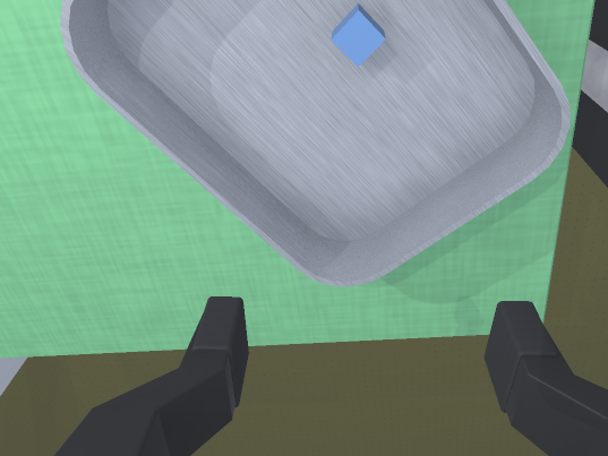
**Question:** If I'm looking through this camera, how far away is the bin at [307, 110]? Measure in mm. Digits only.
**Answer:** 381

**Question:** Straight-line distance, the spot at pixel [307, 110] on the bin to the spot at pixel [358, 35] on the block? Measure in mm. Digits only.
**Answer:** 74

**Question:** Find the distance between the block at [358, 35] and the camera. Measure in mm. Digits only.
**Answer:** 325

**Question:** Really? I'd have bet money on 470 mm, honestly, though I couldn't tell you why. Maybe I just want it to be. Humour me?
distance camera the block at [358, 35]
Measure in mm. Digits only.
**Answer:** 325

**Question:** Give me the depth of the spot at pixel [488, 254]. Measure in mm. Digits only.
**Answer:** 443

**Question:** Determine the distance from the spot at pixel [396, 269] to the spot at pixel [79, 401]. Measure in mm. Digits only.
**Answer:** 1877

